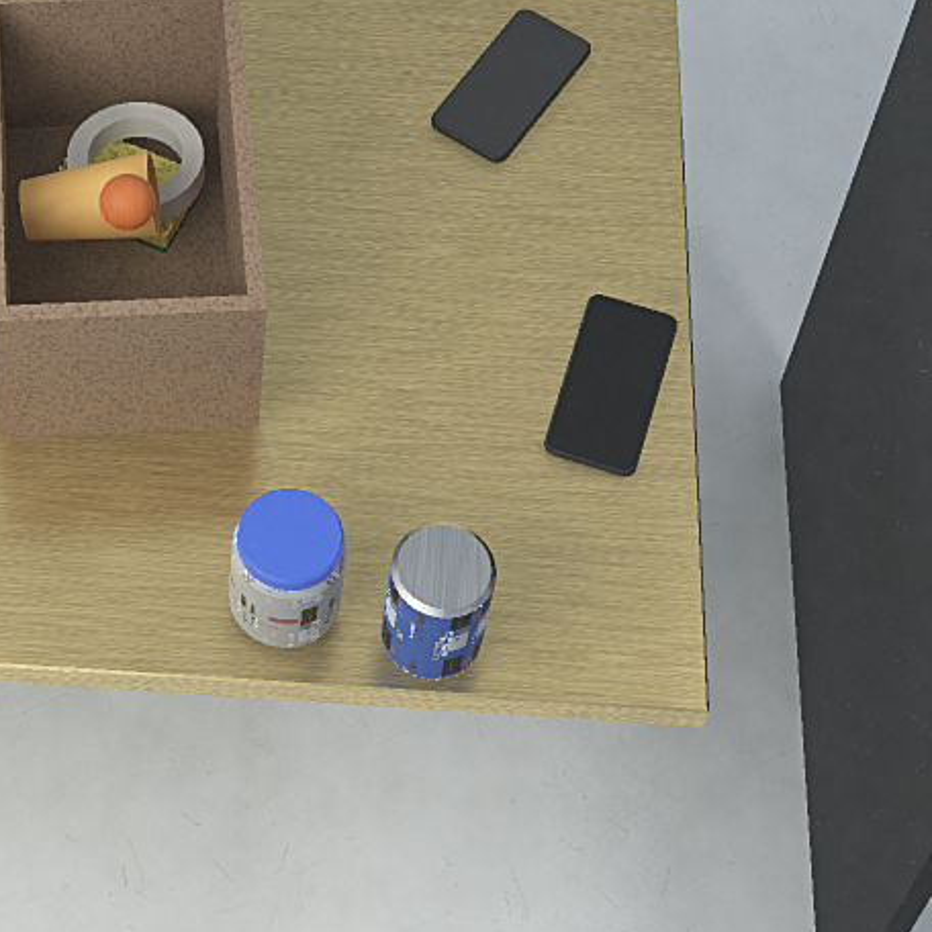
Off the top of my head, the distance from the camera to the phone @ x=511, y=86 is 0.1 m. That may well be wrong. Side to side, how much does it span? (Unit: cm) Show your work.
Distance: about 241.0 cm
Endpoints: (479, 59), (544, 111)
Apparent span = sqrt((544 - 479)^2 + (111 - 59)^2) = 83 px
Focal length: about 2910 px
True span = distance * apparent span / focal length = 241.0 * 83 / 2910 = 6.9 cm
